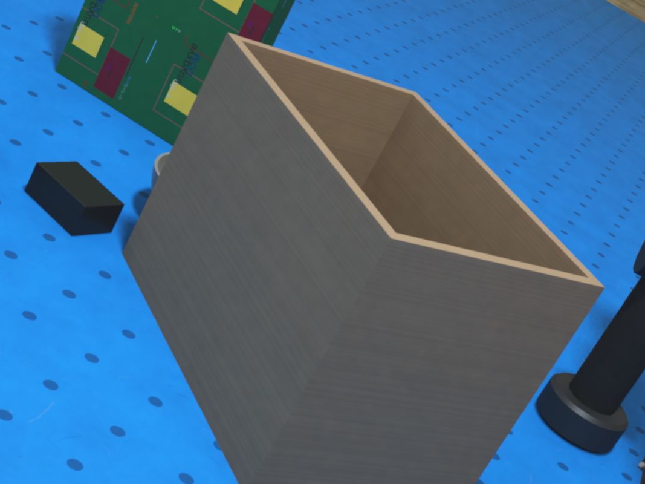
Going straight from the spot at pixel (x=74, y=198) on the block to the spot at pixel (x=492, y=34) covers 179 cm.
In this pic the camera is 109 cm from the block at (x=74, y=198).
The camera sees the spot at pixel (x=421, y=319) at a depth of 86 cm.
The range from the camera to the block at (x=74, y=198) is 109 cm.
